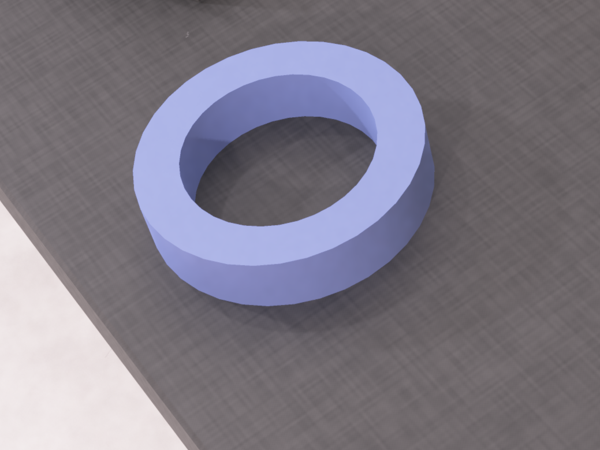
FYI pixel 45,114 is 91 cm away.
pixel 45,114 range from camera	91 cm
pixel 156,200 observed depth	81.6 cm
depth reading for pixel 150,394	81.1 cm
